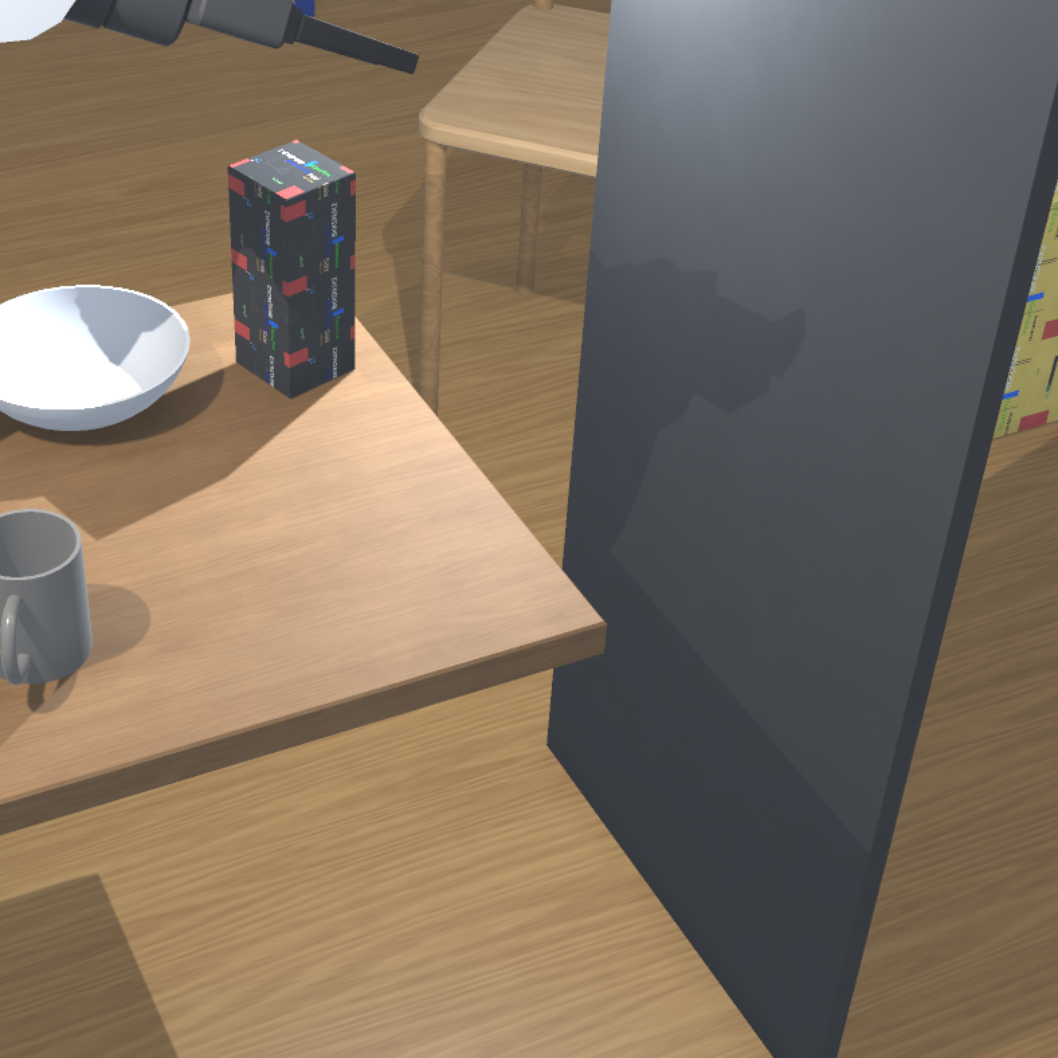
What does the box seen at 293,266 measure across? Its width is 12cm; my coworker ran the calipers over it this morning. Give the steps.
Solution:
True size = 12.0 cm (as stated)
So the width is 12.0 cm.
